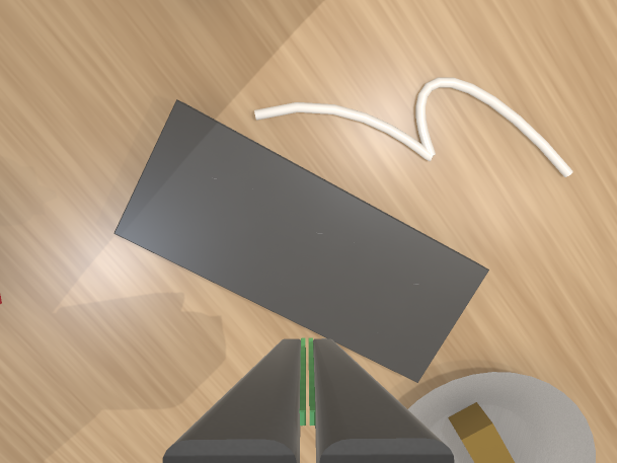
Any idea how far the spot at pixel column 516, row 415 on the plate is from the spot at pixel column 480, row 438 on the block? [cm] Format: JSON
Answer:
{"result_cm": 5.1}
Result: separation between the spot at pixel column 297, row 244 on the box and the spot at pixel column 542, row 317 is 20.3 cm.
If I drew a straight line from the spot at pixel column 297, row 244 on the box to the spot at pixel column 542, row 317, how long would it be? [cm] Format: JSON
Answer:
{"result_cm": 20.3}
